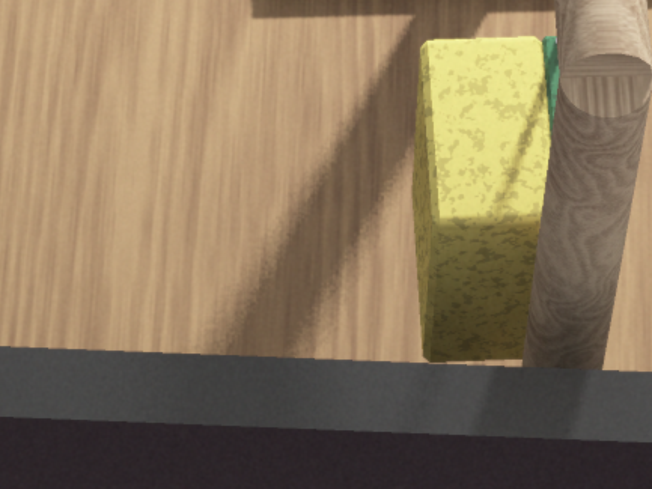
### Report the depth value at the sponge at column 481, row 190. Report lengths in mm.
The sponge at column 481, row 190 has a depth from the camera of 958 millimetres.

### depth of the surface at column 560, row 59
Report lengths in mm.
The camera depth at the surface at column 560, row 59 is 857 millimetres.

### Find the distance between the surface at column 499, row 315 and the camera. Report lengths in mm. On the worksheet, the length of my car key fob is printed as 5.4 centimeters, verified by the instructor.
The surface at column 499, row 315 has a depth from the camera of 1005 millimetres.

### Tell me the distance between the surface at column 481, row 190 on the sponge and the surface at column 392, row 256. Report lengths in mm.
In the real scene, the surface at column 481, row 190 on the sponge and the surface at column 392, row 256 are separated by 289 millimetres, point to point.

